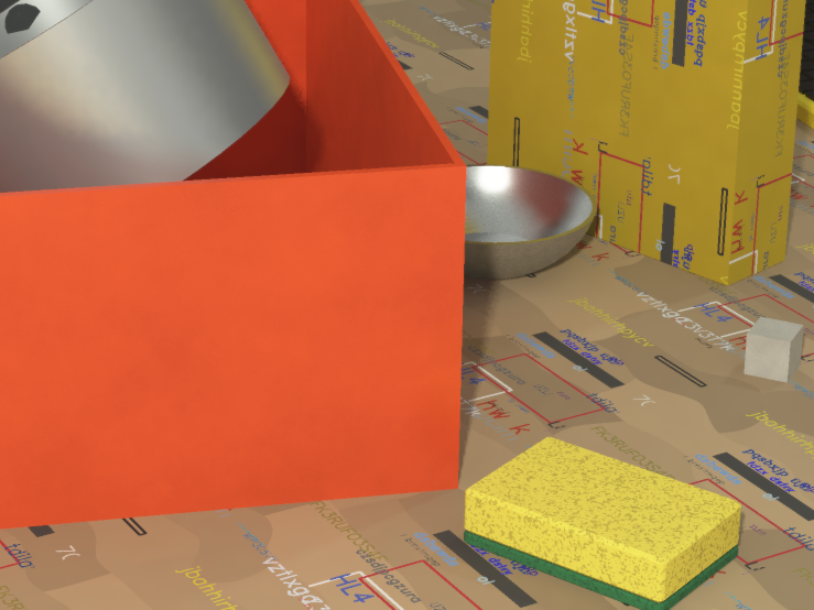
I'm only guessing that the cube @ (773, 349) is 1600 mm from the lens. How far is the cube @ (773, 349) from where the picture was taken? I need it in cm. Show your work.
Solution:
Physical size ≈ 3.0 cm
Edge pixels: (746, 344), (800, 354)
Size in pixels = √((800 − 746)² + (354 − 344)²) = 55 px
Focal length ≈ 2580 px
Distance = focal length × physical size / size in pixels = 2580 × 3.0 / 55 = 140.7 cm
